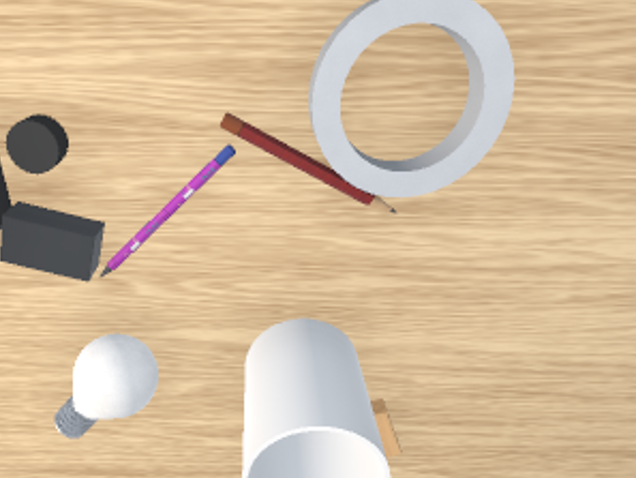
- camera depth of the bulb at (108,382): 34 cm
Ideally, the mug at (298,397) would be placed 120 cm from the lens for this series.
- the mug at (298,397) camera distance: 31 cm
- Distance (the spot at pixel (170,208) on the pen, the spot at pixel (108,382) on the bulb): 12 cm
